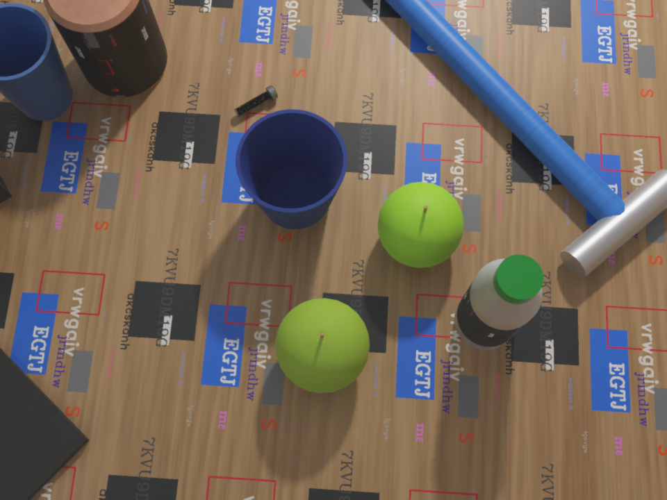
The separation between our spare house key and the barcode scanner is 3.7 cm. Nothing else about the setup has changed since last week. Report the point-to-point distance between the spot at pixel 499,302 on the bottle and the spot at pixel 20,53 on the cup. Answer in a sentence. Measured point to point, the spot at pixel 499,302 on the bottle and the spot at pixel 20,53 on the cup are 44 cm apart.
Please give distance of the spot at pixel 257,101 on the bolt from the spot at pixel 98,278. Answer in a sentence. In the real scene, the spot at pixel 257,101 on the bolt and the spot at pixel 98,278 are separated by 19.8 cm, point to point.
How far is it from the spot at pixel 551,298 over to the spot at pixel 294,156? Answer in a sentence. A string stretched from the spot at pixel 551,298 to the spot at pixel 294,156 would measure 23.7 cm.
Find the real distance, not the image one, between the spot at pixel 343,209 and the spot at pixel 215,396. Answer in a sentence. From the spot at pixel 343,209 to the spot at pixel 215,396 it is 18.2 cm.
